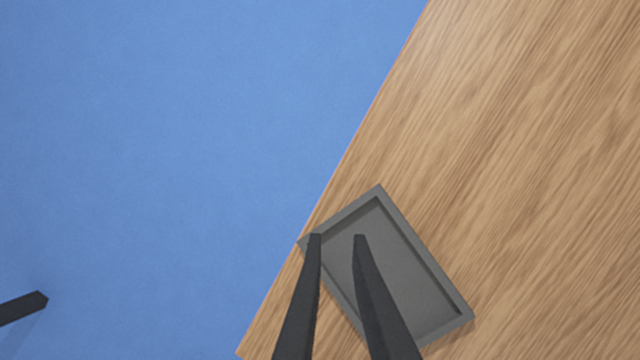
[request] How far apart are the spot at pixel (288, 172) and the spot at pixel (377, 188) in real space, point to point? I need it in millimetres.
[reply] 901
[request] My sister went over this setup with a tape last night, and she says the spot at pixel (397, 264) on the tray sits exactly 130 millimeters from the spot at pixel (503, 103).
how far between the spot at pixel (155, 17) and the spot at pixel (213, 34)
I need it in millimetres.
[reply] 221
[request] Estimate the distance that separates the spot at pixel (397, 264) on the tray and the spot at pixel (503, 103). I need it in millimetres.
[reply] 130
